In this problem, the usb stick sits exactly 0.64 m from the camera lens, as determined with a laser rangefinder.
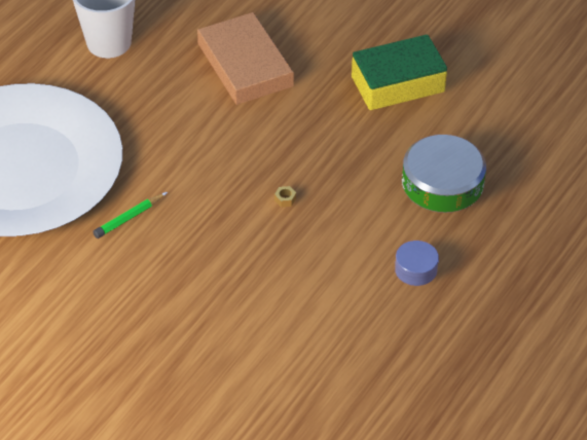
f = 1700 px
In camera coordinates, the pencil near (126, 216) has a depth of 1.74 m.
